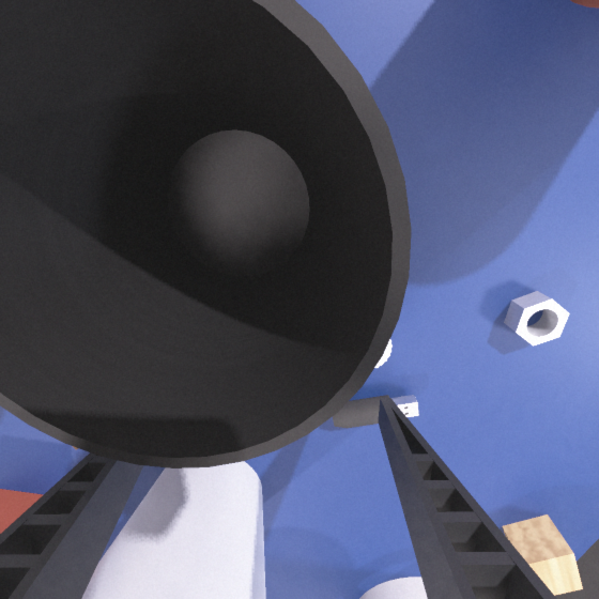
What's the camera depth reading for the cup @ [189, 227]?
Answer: 0.143 m
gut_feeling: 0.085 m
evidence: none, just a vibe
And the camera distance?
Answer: 0.143 m
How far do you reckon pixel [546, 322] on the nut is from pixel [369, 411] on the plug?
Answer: 0.088 m
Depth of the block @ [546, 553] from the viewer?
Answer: 0.187 m
